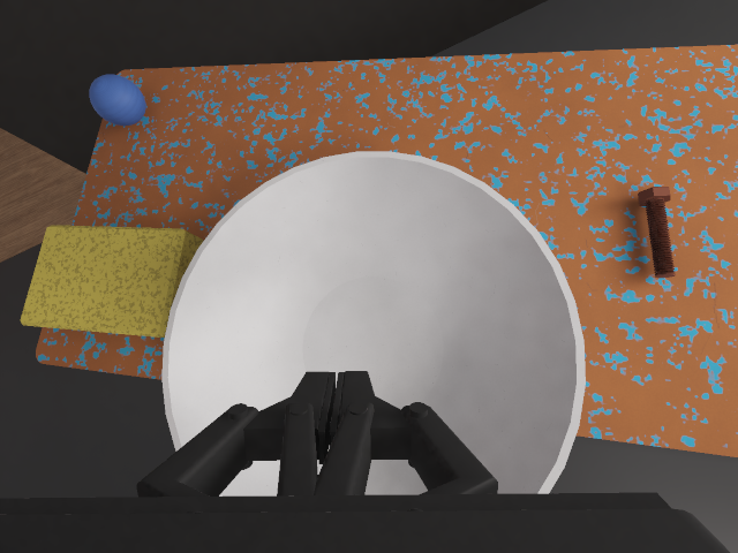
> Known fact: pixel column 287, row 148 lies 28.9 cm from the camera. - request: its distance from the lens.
Pixel column 287, row 148 has a depth from the camera of 28.9 cm.
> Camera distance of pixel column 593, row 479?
Pixel column 593, row 479 sits 20.8 cm from the camera.
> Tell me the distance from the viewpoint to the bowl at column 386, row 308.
The range from the camera to the bowl at column 386, row 308 is 24.3 cm.
